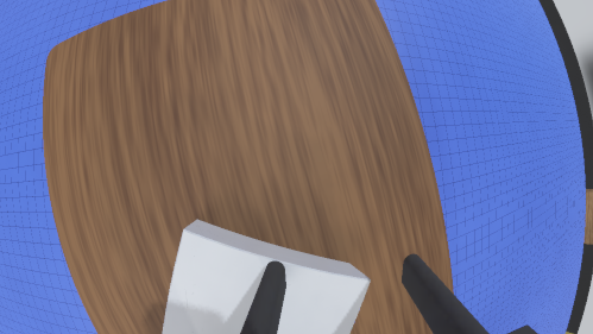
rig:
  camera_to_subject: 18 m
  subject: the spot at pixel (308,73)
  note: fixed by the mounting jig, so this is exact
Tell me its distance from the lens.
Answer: 18 m can't be right. It looks like about 17.7 centimeters.
